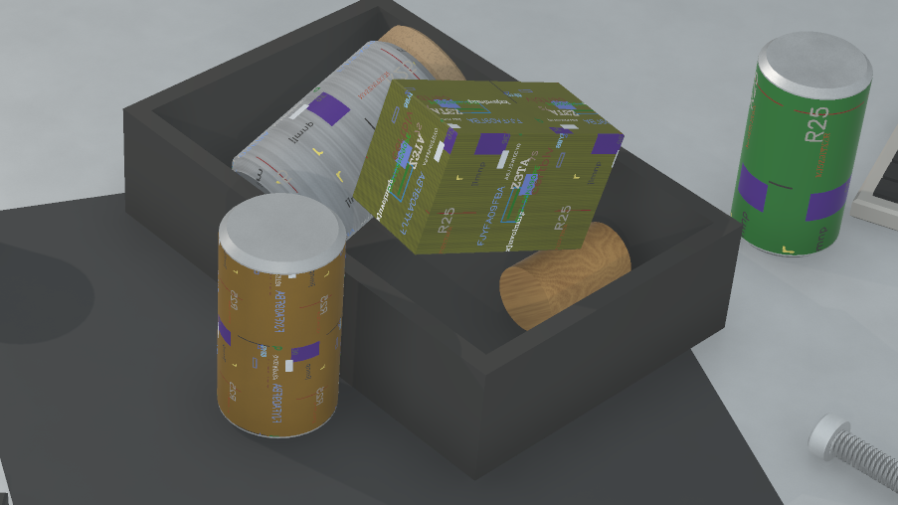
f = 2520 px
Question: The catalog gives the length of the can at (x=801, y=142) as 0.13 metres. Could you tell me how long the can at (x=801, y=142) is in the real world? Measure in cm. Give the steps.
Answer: Real size: about 13.0 cm (from the question)
So the length is 13.0 cm.
